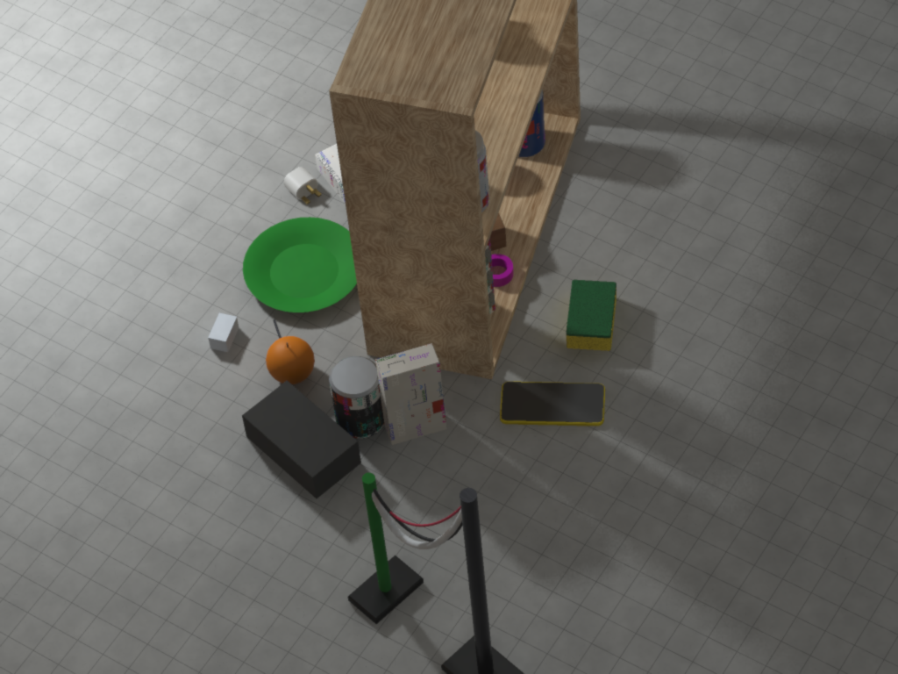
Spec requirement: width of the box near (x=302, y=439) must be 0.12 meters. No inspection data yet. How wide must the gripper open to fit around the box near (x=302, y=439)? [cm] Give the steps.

Depth: about 368.5 cm
Edge pixels: (279, 464), (324, 413)
Size in pixels = sqrt((324 - 279)^2 + (464 - 413)^2) = 68 px
Focal length: about 2560 px
True size = depth * size in pixels / focal length = 368.5 * 68 / 2560 = 9.8 cm
